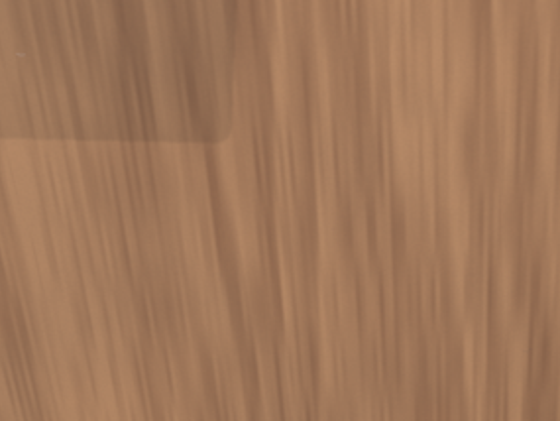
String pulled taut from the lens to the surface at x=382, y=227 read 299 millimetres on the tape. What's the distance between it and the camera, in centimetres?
29.9
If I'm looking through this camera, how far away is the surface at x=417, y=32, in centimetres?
27.6
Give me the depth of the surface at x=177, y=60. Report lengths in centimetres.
27.8
